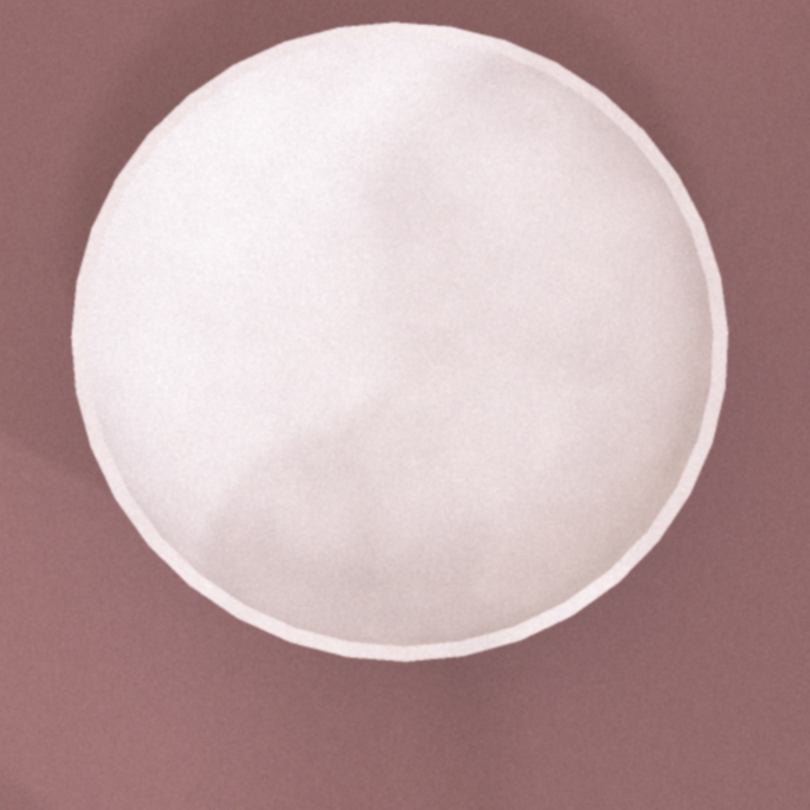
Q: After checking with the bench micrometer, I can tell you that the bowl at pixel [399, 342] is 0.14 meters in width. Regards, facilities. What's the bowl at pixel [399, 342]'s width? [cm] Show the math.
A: Physical size = 14.0 cm (your figure)
There's nothing to calculate: the width is 14.0 cm.
